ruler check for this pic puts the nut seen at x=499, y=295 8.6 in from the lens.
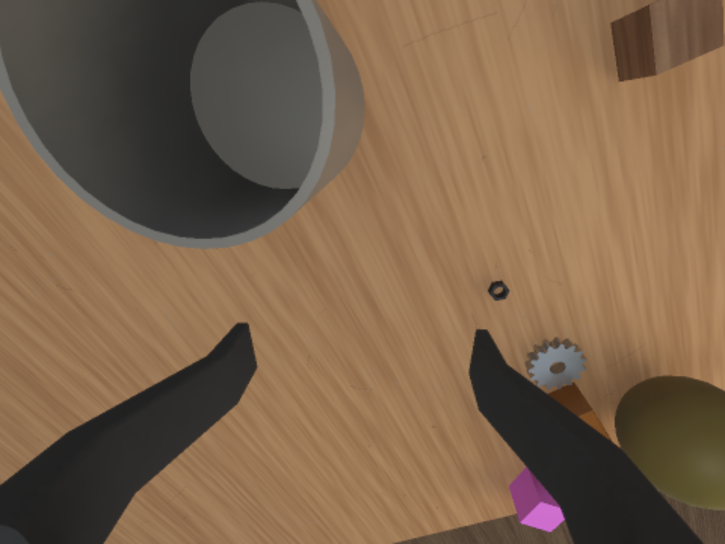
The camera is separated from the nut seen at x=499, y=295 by 8.6 in.
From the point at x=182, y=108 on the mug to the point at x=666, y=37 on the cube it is 9 in.
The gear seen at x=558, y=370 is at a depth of 9.2 in.
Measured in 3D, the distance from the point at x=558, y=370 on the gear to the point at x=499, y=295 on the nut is 3.1 in.
